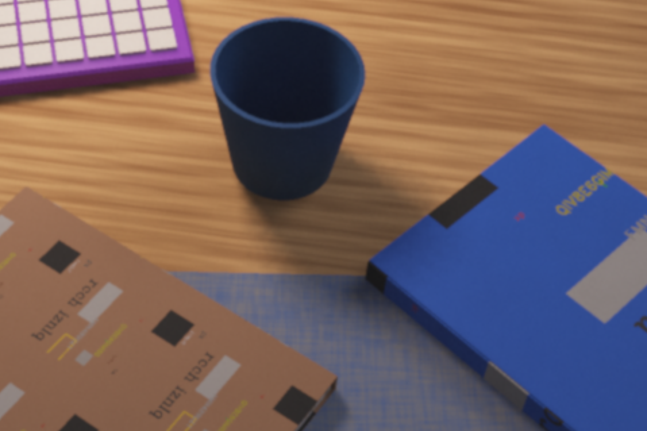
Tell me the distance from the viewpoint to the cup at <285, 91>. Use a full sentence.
The range from the camera to the cup at <285, 91> is 0.749 m.
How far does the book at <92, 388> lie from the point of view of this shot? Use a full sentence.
Seen from the camera, the book at <92, 388> lies at a depth of 0.638 m.
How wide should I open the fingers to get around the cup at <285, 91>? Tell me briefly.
Width-wise, the cup at <285, 91> comes in at 0.079 m.
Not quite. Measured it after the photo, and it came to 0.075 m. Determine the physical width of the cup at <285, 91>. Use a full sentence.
The width across the cup at <285, 91> works out to 0.075 m.
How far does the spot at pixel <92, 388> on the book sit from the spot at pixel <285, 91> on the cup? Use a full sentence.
Measured in 3D, the distance from the spot at pixel <285, 91> on the cup to the spot at pixel <92, 388> on the book is 0.206 m.
